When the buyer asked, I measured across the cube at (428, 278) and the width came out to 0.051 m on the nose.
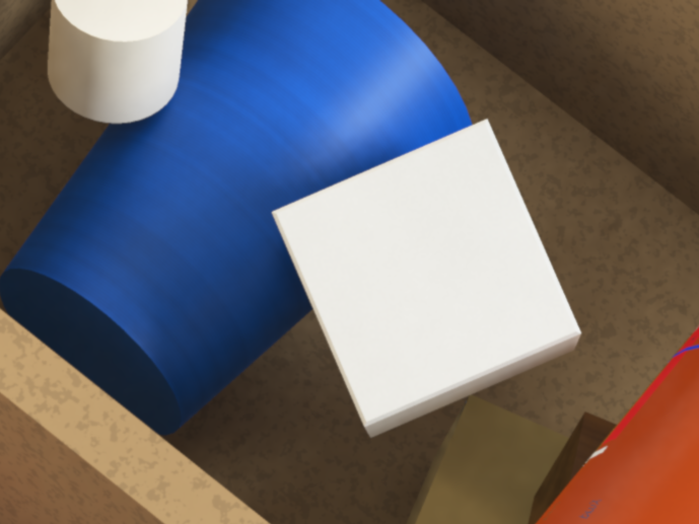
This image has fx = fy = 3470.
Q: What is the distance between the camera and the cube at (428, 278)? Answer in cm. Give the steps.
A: Physical span ≈ 5.1 cm (your figure)
Opposite edges: (321, 324), (536, 231)
Apparent span = √((536 - 321)² + (324 - 231)²) = 234 px
Depth = focal length · physical span / apparent span = 3470 · 5.1 / 234 = 75.6 cm
